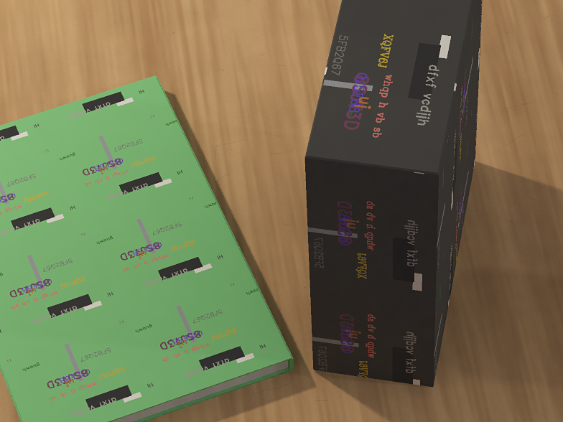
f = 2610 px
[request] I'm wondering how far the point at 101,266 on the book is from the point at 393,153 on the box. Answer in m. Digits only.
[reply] 0.24
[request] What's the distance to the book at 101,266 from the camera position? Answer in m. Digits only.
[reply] 1.43
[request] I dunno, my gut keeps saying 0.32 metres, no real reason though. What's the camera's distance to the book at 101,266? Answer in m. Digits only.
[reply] 1.43
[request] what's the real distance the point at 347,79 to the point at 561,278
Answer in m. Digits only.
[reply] 0.22
